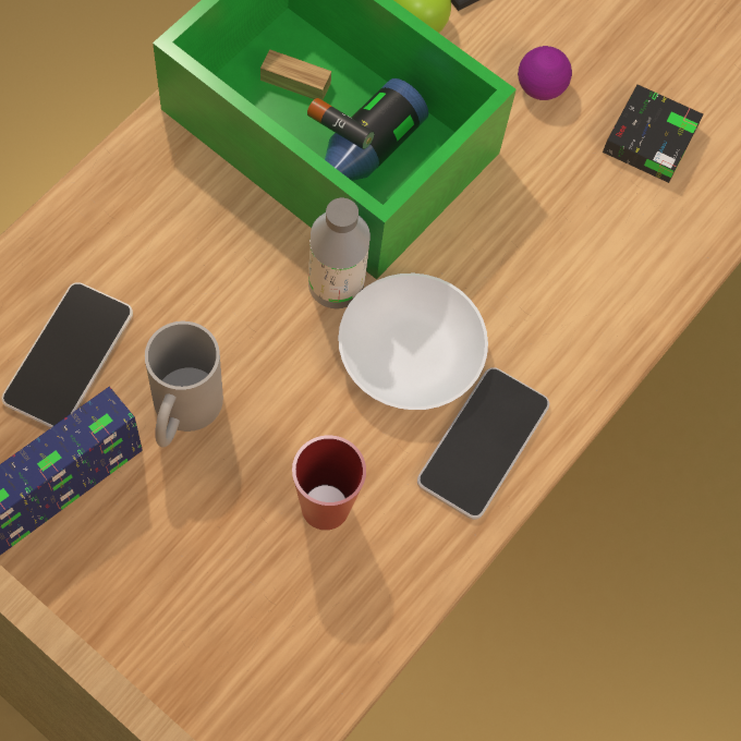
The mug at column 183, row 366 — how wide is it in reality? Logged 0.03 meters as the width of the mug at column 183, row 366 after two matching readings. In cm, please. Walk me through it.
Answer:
True span ~ 3.0 cm (your figure)
No estimate is needed, so the answer is 3.0 cm.
